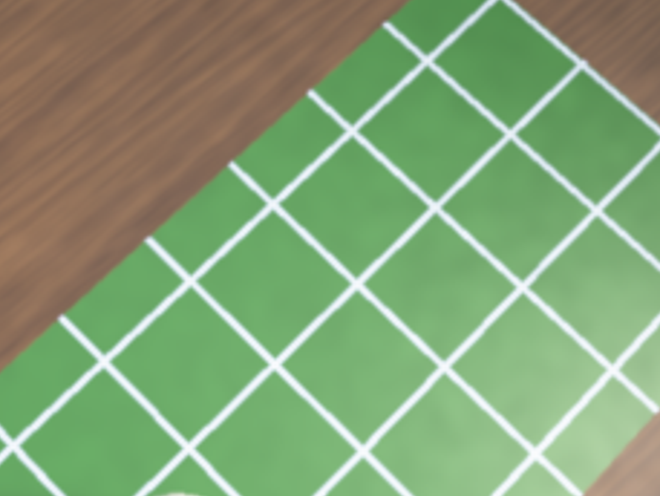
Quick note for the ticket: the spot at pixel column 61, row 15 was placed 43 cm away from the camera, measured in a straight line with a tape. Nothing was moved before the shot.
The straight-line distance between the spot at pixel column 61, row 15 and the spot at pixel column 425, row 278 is 20 cm.
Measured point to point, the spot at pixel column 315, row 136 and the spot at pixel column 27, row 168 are 13 cm apart.
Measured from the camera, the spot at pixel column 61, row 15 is 43 cm away.
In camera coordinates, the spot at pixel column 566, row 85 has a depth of 46 cm.
